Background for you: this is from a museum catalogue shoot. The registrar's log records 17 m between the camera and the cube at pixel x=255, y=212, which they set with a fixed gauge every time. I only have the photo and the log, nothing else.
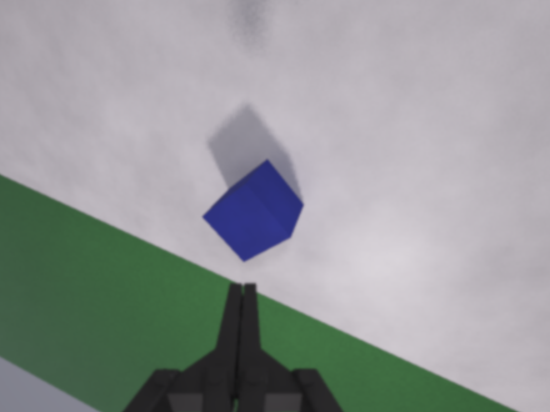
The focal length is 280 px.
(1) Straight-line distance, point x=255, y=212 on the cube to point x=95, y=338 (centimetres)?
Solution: 262.8 cm.
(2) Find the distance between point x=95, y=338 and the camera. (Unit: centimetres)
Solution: 210.2 cm.
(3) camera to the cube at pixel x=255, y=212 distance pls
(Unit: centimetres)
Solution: Roughly 17.1 cm. The 17 m figure must have the wrong number or unit.
